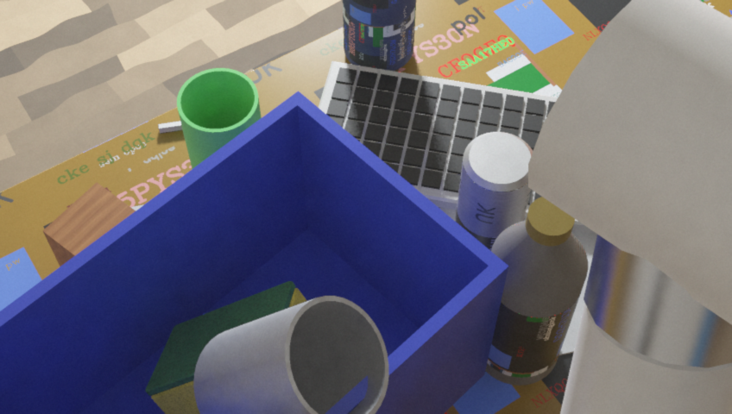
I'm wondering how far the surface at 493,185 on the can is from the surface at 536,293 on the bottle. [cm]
9.4 centimeters.
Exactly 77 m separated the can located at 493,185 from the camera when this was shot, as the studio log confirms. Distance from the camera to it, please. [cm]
77 m can't be right. It looks like about 77 centimeters.
